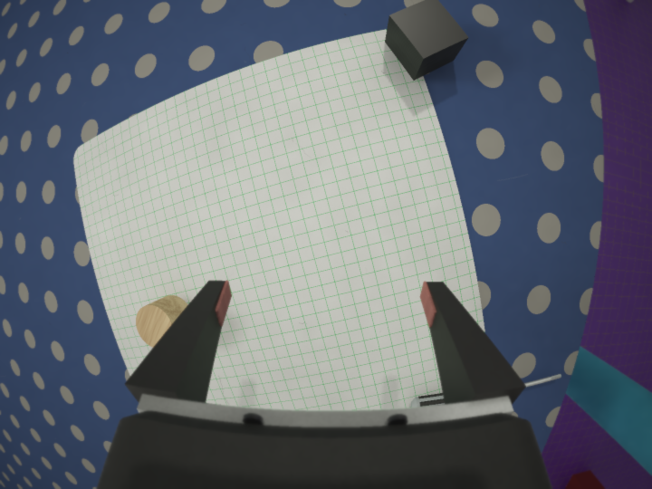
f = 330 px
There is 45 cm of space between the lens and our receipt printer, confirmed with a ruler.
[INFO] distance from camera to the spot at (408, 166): 19.7 cm
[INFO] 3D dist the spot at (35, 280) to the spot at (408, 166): 33.9 cm
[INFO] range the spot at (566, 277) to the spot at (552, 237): 3.2 cm
